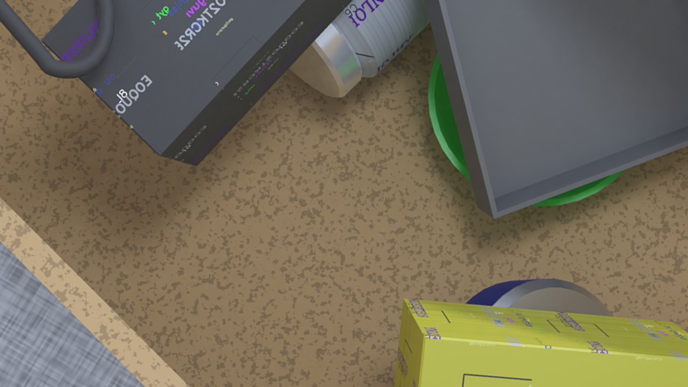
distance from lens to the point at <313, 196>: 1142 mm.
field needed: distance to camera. 1142 mm
